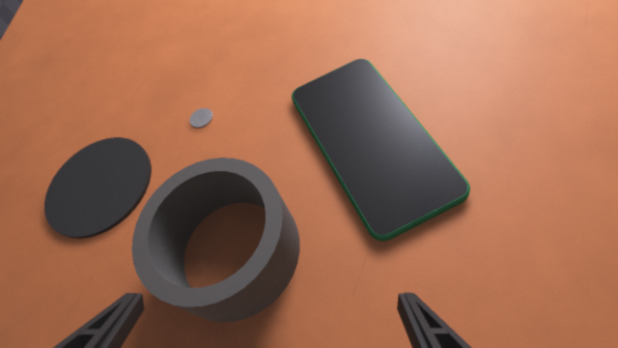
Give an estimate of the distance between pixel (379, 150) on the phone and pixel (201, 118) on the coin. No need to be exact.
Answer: about 6 in
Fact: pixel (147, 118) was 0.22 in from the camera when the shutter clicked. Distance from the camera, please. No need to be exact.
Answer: About 14 in, going by the photo. Is 0.22 in a typo?
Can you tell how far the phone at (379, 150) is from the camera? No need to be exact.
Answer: about 11 in
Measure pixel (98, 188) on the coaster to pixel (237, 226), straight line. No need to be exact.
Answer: about 5 in
